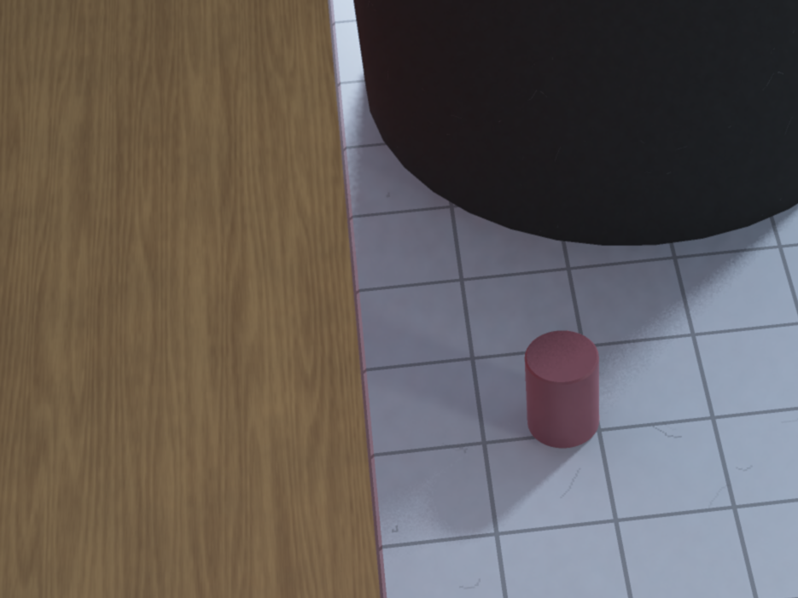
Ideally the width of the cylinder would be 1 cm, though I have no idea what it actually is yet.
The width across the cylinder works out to 2.2 cm.
